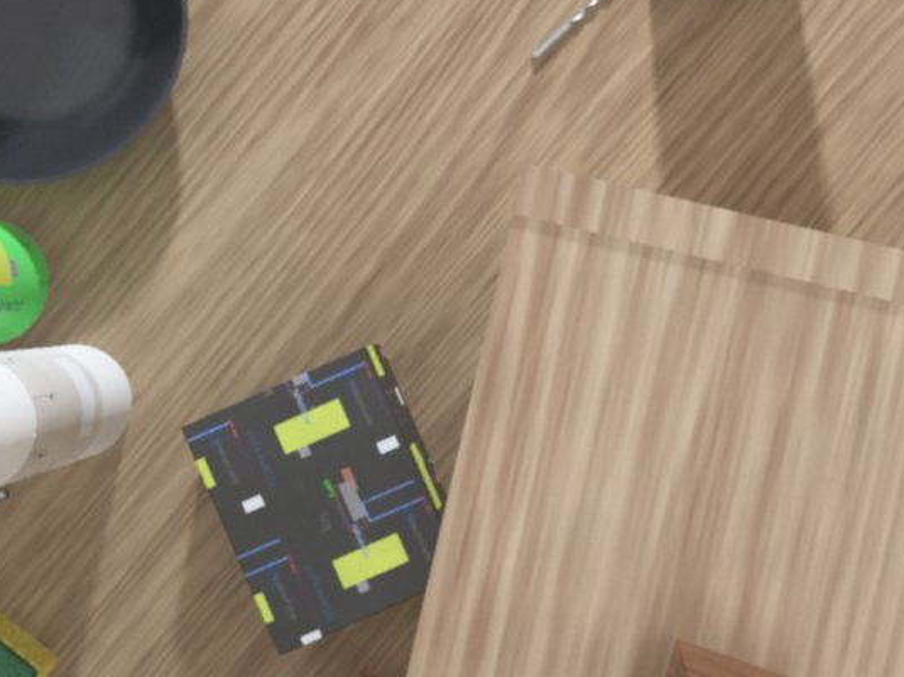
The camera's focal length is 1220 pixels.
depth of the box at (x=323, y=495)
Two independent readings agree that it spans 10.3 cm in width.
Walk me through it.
Actual size ≈ 10.3 cm, as given
Edges: (231, 541), (428, 455)
Size in the image = sqrt((428 - 231)^2 + (541 - 455)^2) = 215 px
Distance from the camera = focal length * actual size / size in the image = 1220 * 10.3 / 215 = 58.4 cm
